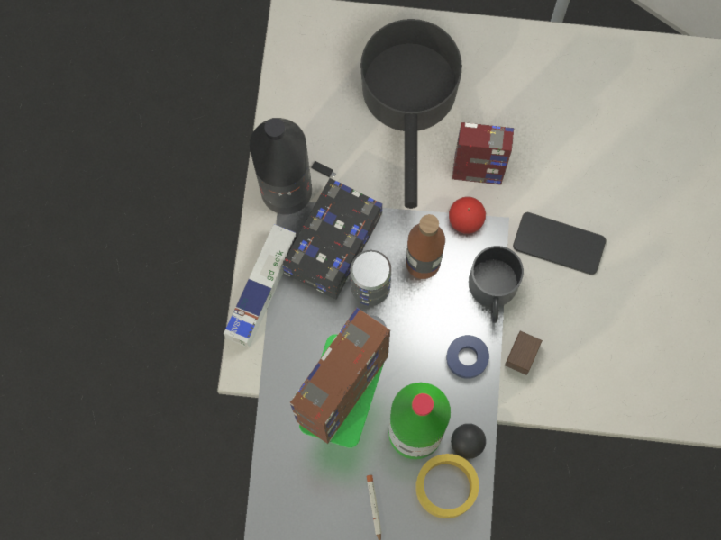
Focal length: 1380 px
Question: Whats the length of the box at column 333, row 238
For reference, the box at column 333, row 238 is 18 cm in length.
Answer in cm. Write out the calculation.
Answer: True size = 18.0 cm (as stated)
Answer: 18.0 cm
